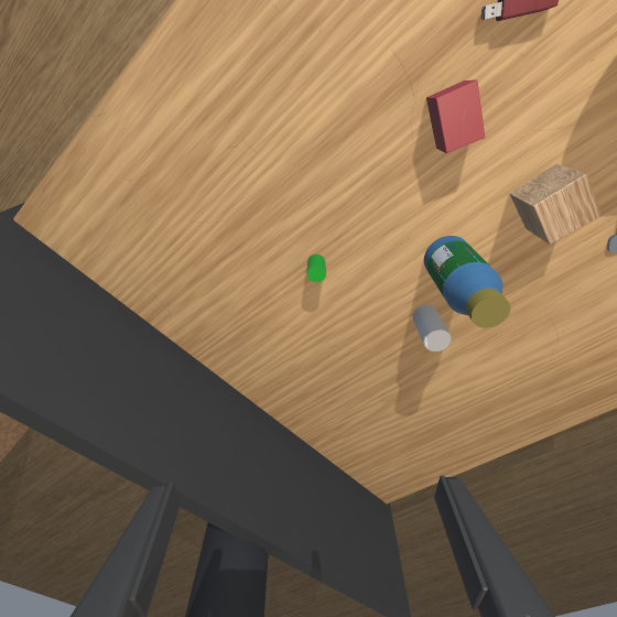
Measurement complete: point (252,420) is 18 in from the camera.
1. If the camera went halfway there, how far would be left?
9 in.
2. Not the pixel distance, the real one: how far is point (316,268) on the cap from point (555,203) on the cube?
8.2 in.
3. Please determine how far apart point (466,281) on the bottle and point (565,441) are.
85.6 in.
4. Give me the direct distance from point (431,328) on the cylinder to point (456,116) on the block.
7.5 in.
